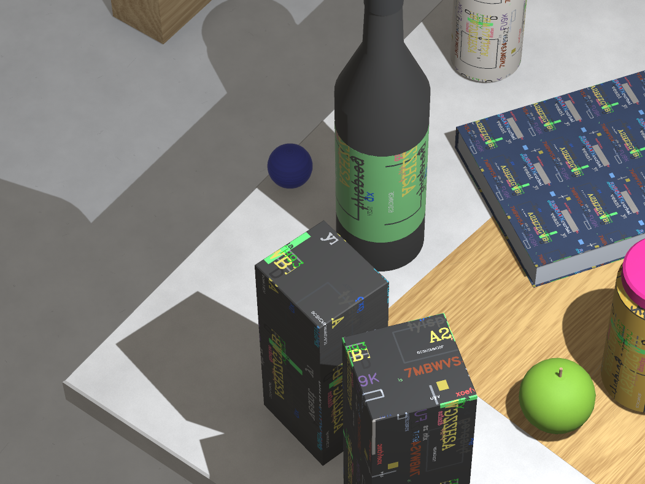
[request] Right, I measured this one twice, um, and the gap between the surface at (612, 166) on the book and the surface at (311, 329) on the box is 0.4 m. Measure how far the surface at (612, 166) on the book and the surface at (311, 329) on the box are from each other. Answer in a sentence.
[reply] As the crow flies, the surface at (612, 166) on the book to the surface at (311, 329) on the box is 0.4 m.
